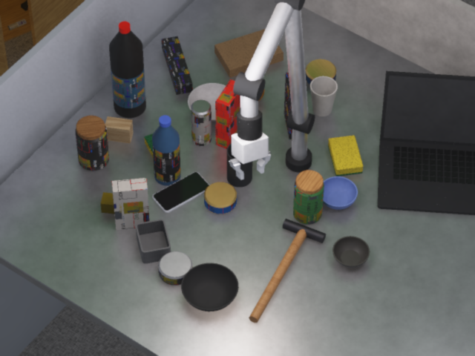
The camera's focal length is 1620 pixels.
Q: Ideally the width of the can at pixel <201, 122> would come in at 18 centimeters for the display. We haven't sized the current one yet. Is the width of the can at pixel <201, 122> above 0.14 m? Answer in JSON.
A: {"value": false}
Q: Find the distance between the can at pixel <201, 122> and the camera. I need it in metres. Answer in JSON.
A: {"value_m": 4.22}
